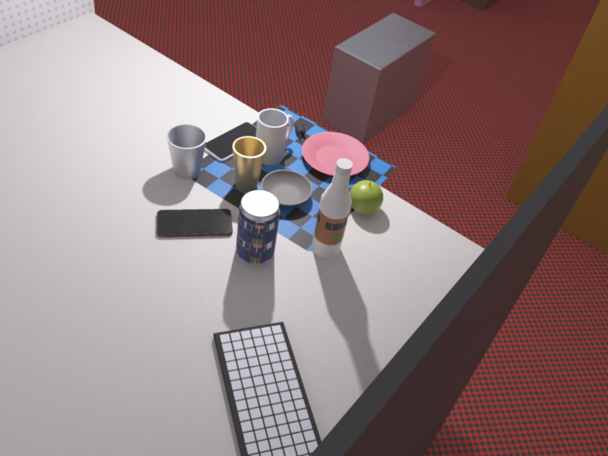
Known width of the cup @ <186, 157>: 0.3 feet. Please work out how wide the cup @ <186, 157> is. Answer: 0.3 feet
